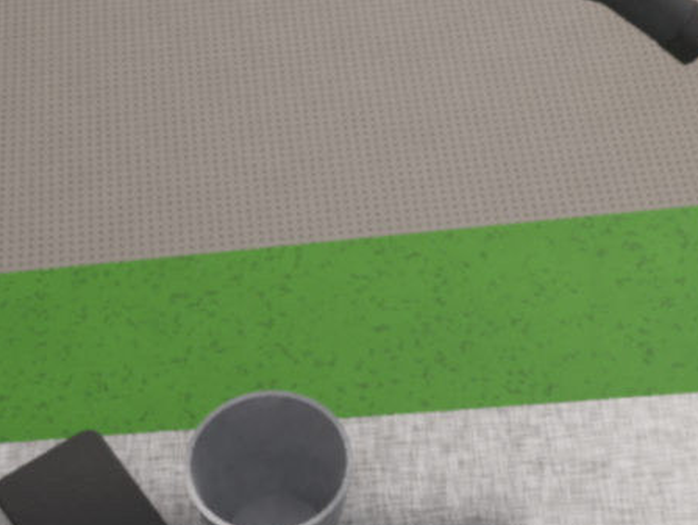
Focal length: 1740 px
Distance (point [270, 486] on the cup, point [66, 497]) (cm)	11.4
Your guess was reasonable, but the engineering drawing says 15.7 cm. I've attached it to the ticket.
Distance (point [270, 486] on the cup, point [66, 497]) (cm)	15.7
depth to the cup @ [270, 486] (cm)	134.5
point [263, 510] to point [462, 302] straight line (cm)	25.7
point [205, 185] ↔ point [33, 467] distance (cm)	148.4
